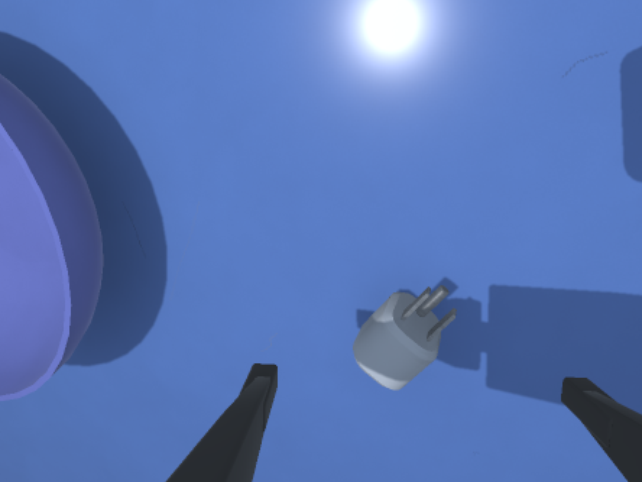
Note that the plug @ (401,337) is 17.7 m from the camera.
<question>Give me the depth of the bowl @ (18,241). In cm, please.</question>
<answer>The bowl @ (18,241) sits about 27.2 centimetres away.</answer>
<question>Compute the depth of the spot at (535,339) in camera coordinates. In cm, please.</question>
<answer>19.5 centimetres from the camera.</answer>
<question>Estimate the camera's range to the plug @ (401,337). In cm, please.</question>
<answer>It looks closer to 17.7 centimetres, so I'd double-check that 17.7 m.</answer>
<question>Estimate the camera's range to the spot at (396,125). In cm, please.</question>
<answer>Roughly 18.5 centimetres.</answer>
